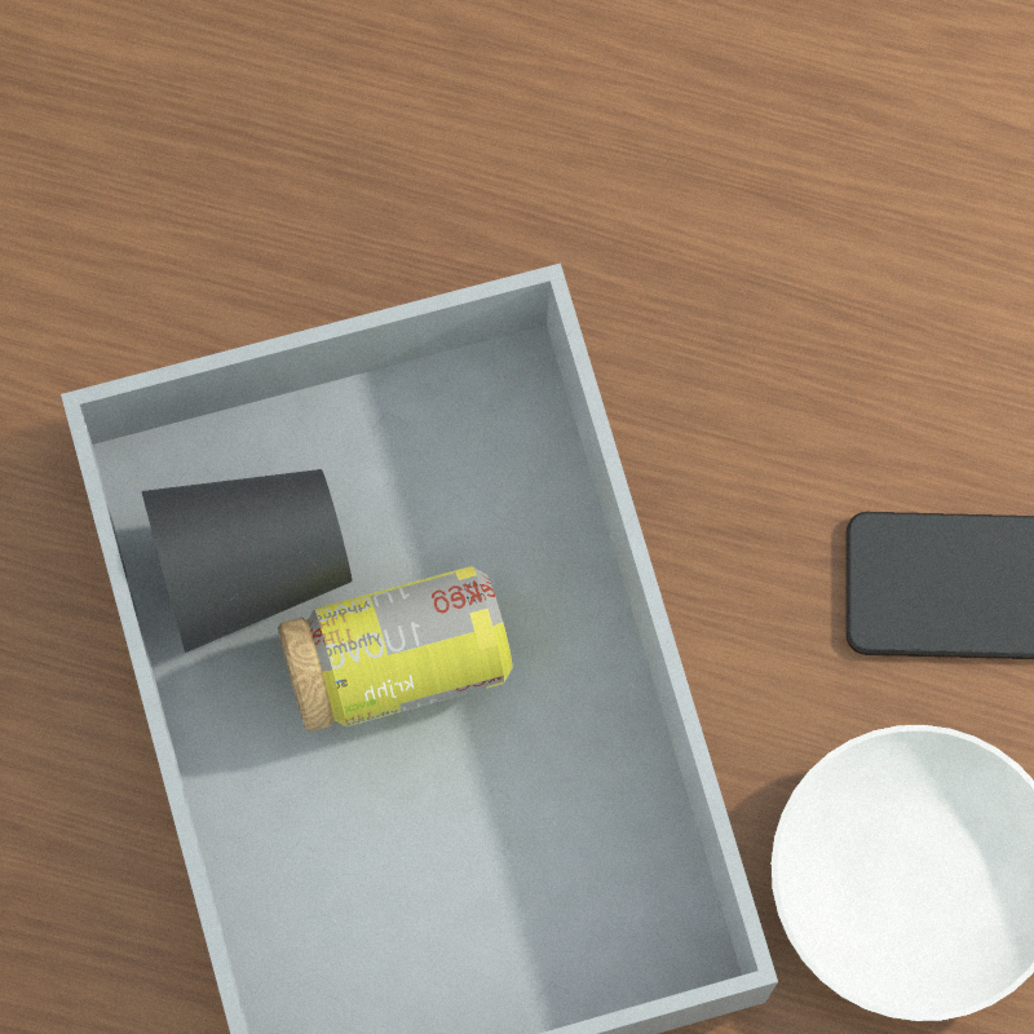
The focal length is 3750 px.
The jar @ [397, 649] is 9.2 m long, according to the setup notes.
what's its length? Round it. Roughly 0.1 m. The 9.2 m figure must have the wrong number or unit.
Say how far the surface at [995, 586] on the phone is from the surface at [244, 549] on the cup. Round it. About 0.4 m
